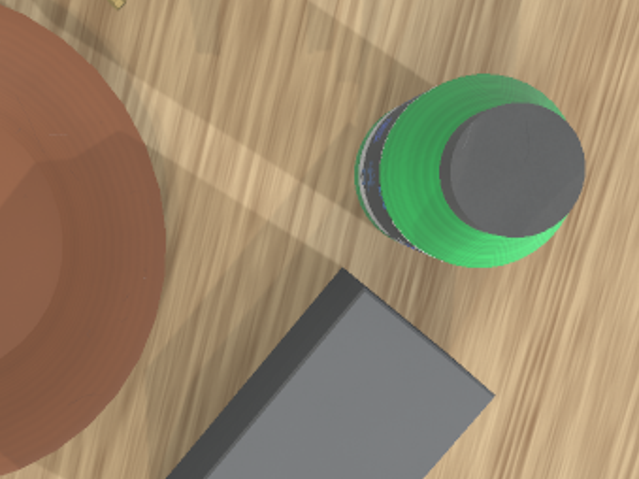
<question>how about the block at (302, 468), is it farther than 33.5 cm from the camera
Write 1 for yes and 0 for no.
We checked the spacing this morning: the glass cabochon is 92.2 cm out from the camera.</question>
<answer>0</answer>
